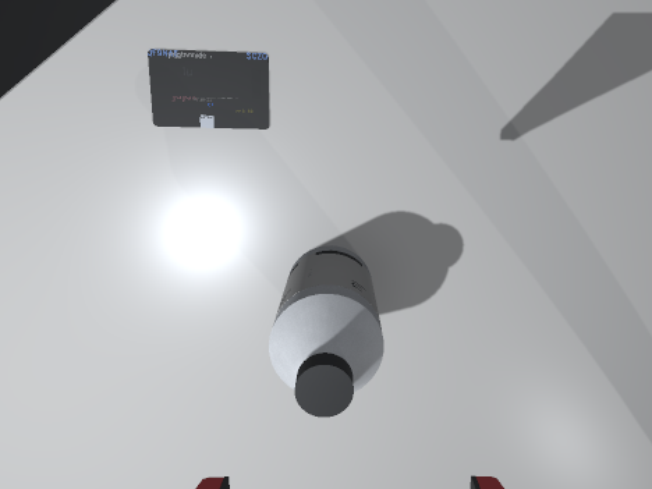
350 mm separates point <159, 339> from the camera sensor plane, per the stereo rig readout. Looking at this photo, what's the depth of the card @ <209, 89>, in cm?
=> 30.6 cm
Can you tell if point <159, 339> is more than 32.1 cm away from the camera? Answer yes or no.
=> yes
